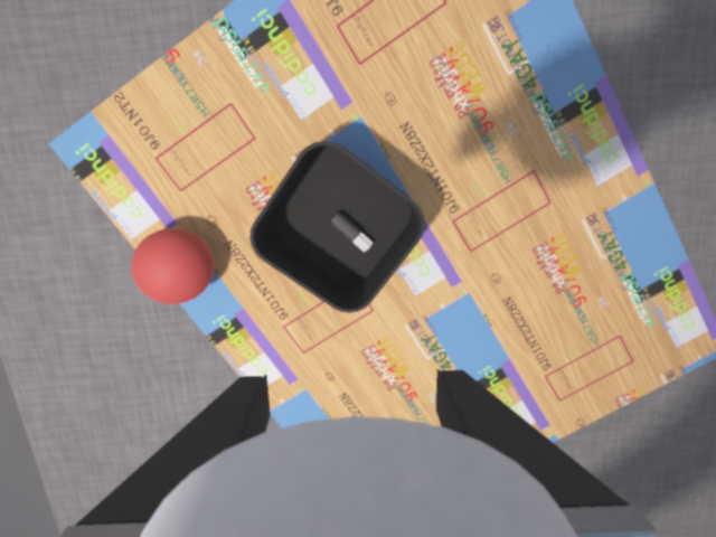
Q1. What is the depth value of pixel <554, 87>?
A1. Maybe 14.6 inches.

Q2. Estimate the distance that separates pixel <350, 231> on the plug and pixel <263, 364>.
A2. Roughly 6.7 inches.

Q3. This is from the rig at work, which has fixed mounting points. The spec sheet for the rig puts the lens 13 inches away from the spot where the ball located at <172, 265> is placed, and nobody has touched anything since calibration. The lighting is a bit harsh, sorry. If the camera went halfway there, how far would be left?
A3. It works out to 6.5 inches.

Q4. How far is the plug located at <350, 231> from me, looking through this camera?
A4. The camera is 14.6 inches from the plug located at <350, 231>.

